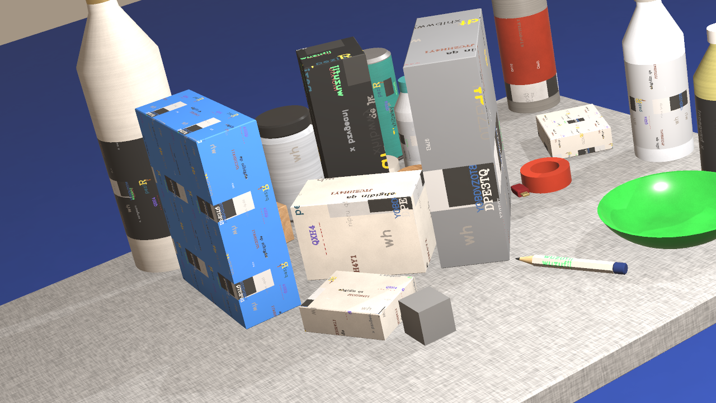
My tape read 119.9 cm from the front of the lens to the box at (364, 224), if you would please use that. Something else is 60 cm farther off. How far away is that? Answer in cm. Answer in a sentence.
Going by the figure you gave, it's 179.9 cm.
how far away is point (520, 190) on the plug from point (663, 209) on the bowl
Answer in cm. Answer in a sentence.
I get 16.8 cm.
